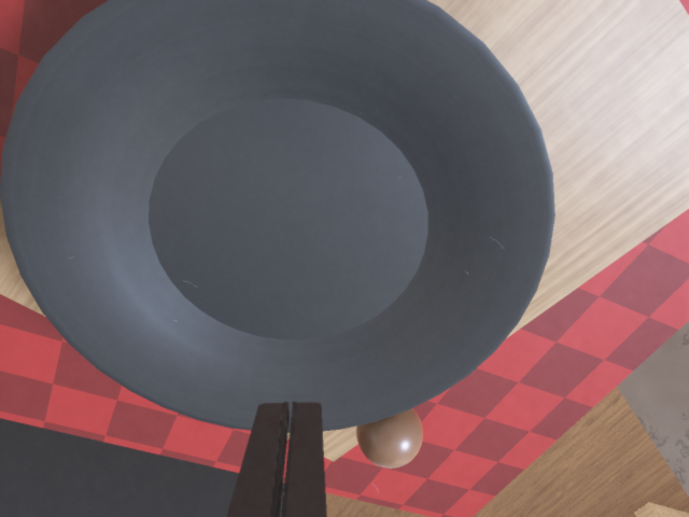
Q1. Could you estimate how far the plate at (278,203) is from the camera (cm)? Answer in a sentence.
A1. The camera is separated from the plate at (278,203) by 19 cm.

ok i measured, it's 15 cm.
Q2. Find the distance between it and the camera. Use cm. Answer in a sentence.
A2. The plate at (278,203) has a depth from the camera of 15 cm.

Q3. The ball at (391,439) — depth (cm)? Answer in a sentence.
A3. Measured from the camera, the ball at (391,439) is 18.4 cm away.

